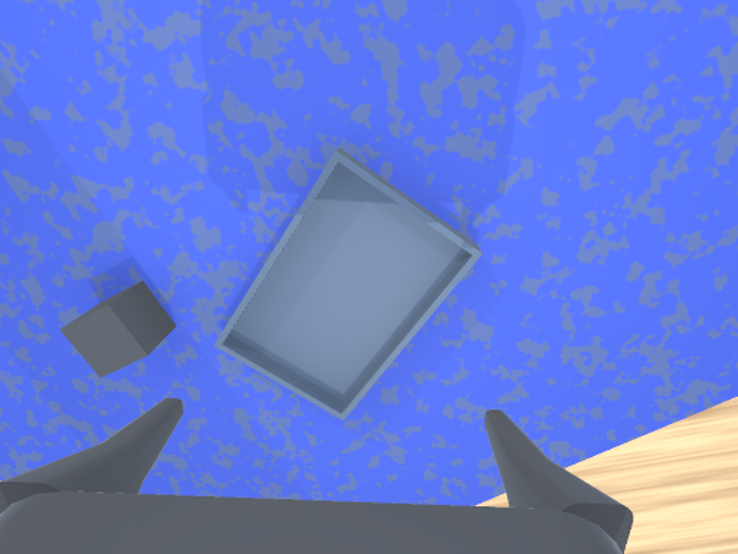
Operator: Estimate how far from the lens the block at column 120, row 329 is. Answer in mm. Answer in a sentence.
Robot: The block at column 120, row 329 has a depth from the camera of 209 millimetres.
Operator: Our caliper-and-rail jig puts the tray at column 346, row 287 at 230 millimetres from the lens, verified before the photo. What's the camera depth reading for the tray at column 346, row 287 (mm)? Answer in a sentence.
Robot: The distance between the lens and the tray at column 346, row 287 is 230 millimetres.
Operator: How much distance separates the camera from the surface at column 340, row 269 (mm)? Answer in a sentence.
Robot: Relative to the camera, the surface at column 340, row 269 sits at a depth of 226 millimetres.
